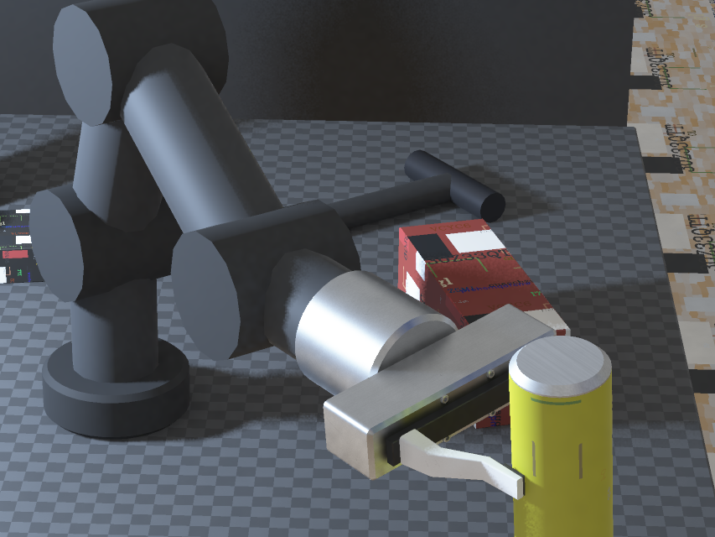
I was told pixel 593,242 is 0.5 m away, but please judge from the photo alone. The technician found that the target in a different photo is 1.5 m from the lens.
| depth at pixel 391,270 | 1.9 m |
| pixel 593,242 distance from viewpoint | 2 m |
